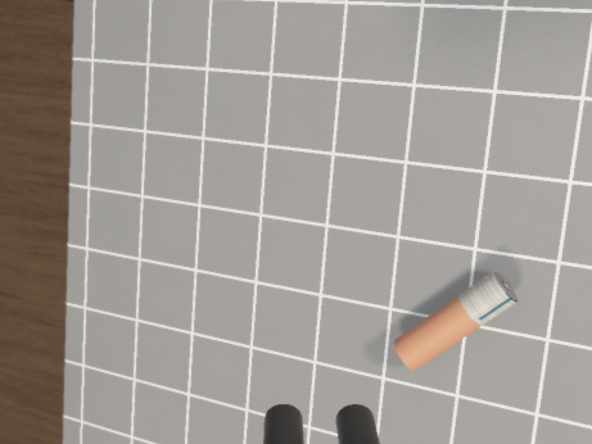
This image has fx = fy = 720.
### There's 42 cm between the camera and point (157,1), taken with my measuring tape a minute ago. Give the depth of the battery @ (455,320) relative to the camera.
36.8 cm.

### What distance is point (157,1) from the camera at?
42 cm.

